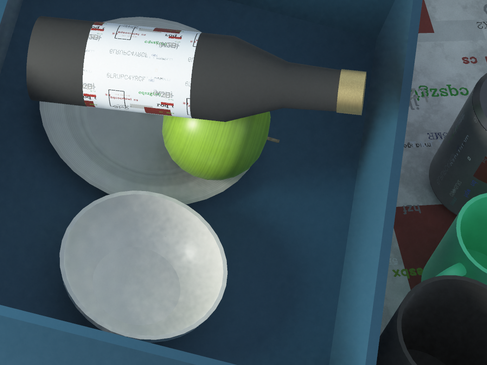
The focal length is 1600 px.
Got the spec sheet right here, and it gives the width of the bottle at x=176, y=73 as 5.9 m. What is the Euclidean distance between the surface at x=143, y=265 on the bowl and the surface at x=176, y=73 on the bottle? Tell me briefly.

Around 15.4 centimetres, point to point.

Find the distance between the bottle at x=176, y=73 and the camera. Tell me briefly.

108.9 centimetres, roughly.

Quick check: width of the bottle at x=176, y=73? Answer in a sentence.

I think there's been a mix-up: it looks like 5.9 centimetres, not 5.9 m.

